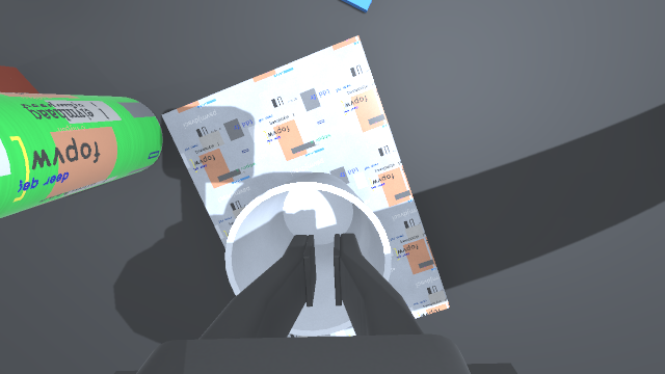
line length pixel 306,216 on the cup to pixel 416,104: 0.11 m.
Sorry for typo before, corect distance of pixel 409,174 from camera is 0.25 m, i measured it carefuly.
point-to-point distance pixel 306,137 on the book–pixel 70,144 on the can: 0.12 m.
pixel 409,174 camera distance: 0.25 m.
